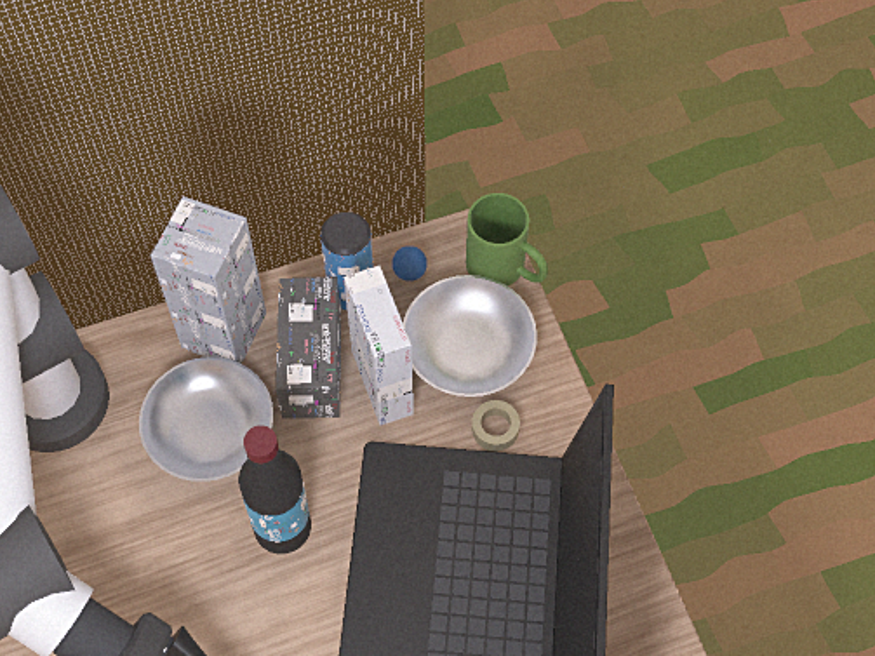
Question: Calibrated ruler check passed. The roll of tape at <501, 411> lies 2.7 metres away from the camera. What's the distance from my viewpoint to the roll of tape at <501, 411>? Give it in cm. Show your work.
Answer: Depth ≈ 270.0 cm (your figure)
No estimate is needed, so the answer is 270.0 cm.
